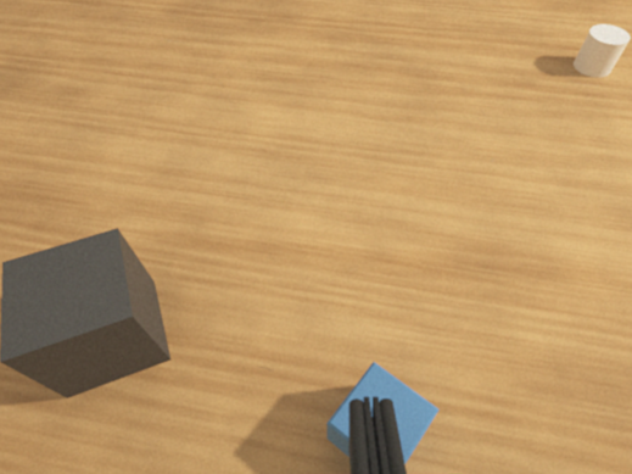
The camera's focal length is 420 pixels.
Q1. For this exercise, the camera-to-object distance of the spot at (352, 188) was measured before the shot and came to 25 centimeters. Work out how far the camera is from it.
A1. 25 centimeters

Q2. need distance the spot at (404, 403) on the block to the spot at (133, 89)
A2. 28.6 centimeters

